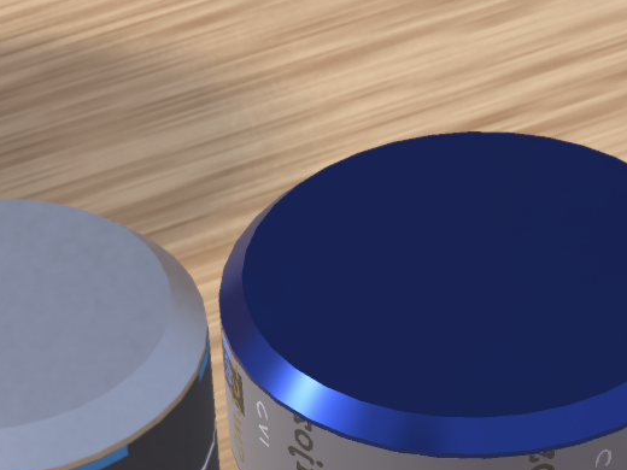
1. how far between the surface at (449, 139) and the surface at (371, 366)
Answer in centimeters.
6.3 centimetres
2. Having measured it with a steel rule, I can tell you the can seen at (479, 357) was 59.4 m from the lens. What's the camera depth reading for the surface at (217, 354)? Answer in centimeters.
65.3 centimetres
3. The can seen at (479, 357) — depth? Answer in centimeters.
That 59.4 m doesn't fit this picture. I'd estimate 59.4 centimetres.
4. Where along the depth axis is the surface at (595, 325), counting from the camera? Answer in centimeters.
59.9 centimetres
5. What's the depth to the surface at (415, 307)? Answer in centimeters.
60.5 centimetres
